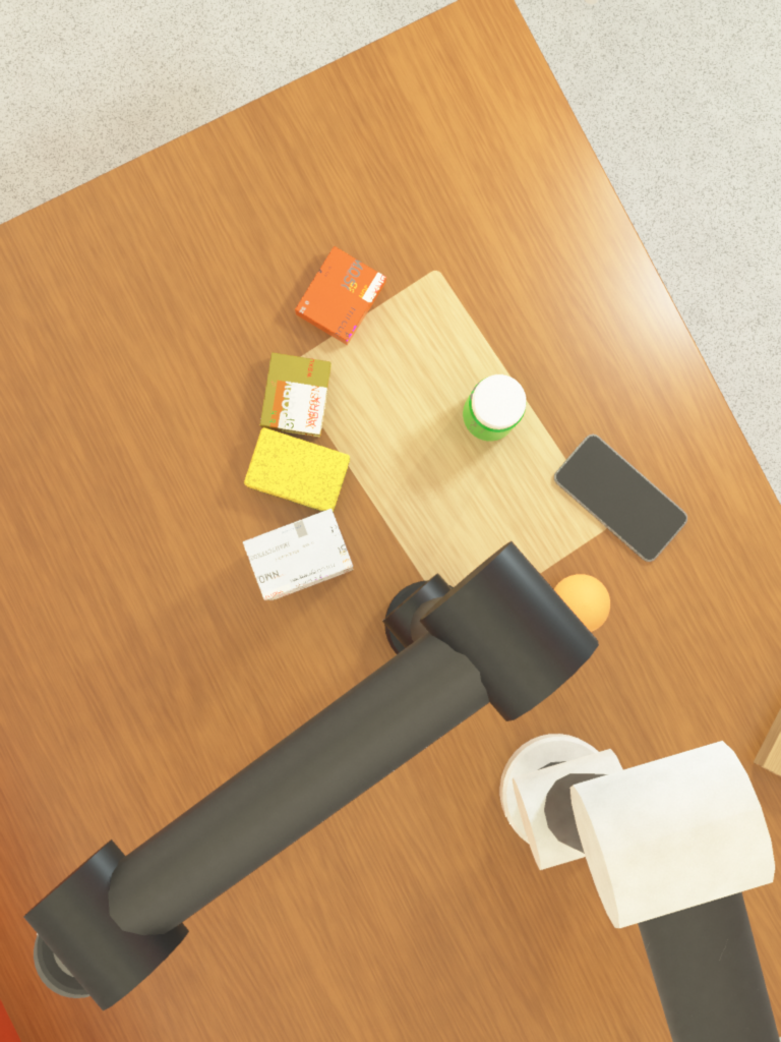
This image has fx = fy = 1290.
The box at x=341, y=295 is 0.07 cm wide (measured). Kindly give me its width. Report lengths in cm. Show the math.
0.07 cm can't be right, so I'll go by the picture.
Distance from the camera ≈ 147.0 cm
Edges: (313, 279), (367, 312)
Span in pixels = √((367 - 313)² + (312 - 279)²) = 63 px
Physical span = distance from the camera · span in pixels / focal length = 147.0 · 63 / 1290 = 7.2 cm
